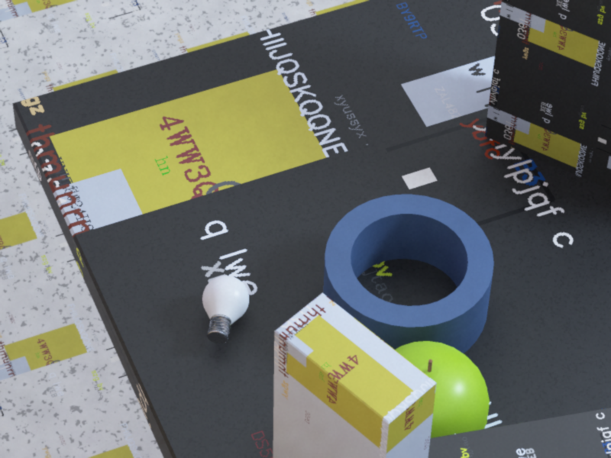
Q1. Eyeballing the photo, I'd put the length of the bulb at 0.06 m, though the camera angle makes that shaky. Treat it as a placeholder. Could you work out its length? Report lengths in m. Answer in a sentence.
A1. The true length of the bulb, not its pixel size, is 0.04 m.

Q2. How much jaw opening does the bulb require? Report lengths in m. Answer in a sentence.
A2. Width-wise, the bulb comes in at 0.03 m.

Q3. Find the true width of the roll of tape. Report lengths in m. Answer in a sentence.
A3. The roll of tape measures 0.11 m across.

